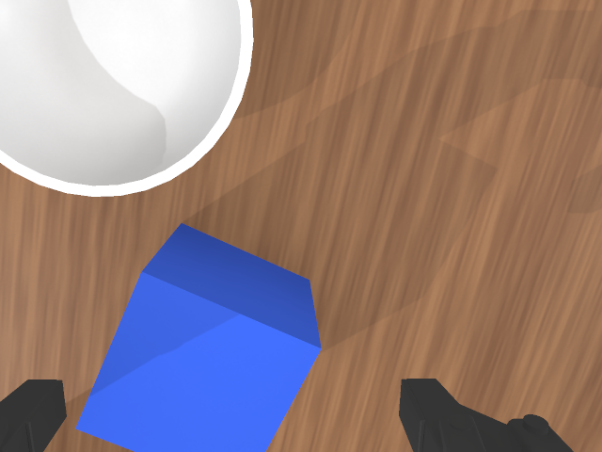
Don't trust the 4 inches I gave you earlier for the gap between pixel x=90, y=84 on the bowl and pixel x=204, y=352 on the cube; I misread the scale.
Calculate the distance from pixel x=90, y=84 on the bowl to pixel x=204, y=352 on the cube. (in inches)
3 inches
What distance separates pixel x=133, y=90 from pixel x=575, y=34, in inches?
5 inches
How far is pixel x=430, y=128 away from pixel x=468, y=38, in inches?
1 inch
